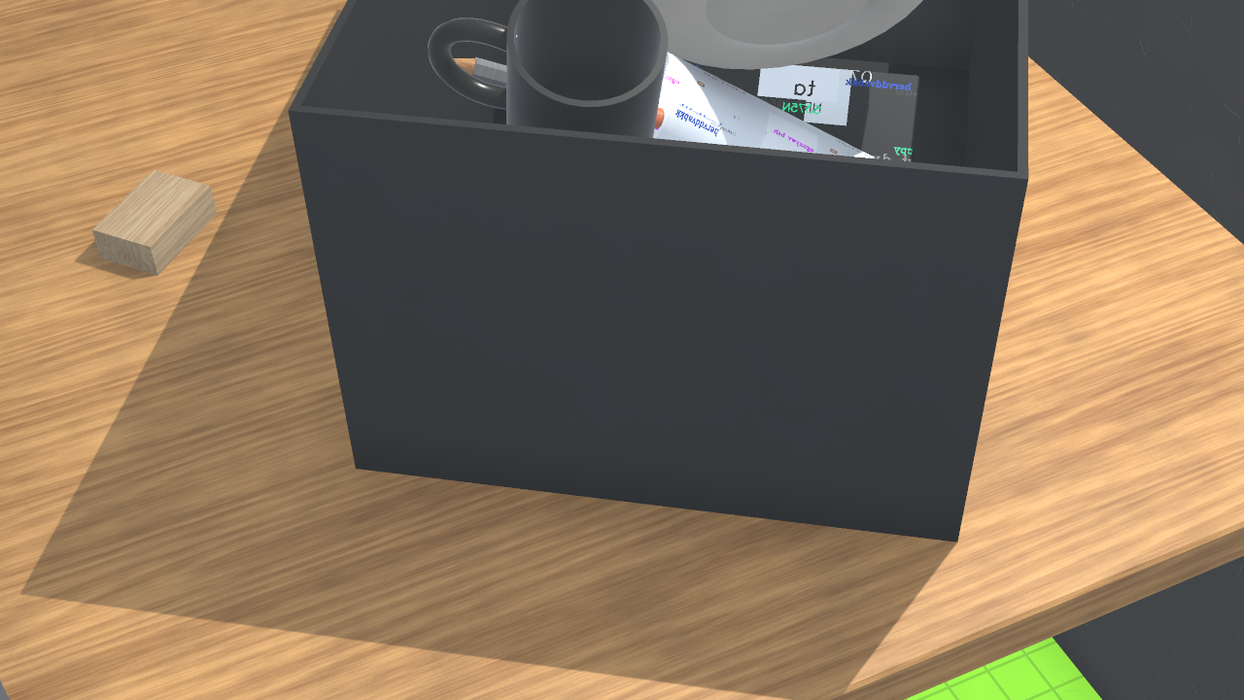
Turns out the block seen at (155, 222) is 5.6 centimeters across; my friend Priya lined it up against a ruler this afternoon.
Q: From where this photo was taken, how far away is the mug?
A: 91.5 centimeters.
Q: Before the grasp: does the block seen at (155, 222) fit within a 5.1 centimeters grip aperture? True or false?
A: False.
